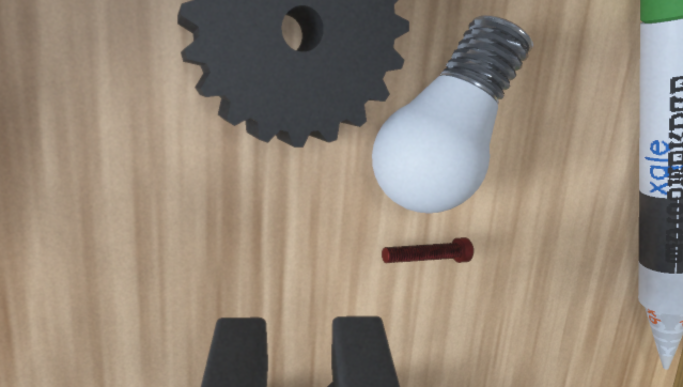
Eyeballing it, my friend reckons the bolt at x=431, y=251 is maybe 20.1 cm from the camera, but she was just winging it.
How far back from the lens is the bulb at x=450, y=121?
11.3 cm
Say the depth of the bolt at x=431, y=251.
14.3 cm
